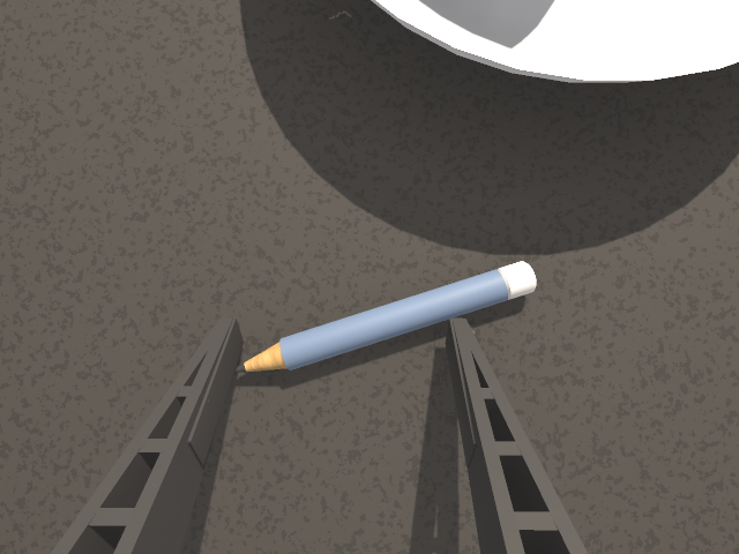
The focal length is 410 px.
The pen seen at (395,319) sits 5in from the camera.
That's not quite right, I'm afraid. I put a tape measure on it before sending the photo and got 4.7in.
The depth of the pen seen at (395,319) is 4.7in.
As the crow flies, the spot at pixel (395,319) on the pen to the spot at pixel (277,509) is 2.7in.
